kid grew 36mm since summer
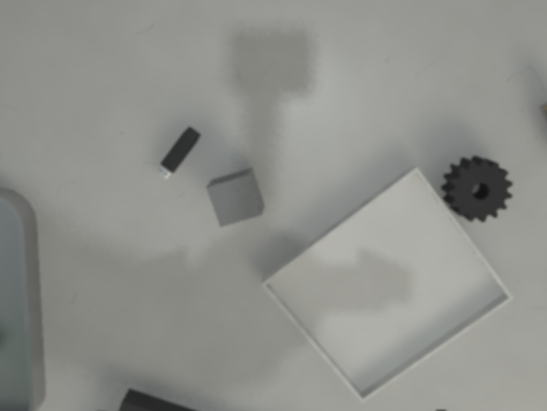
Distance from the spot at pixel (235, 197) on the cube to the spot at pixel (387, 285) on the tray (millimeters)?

About 134mm

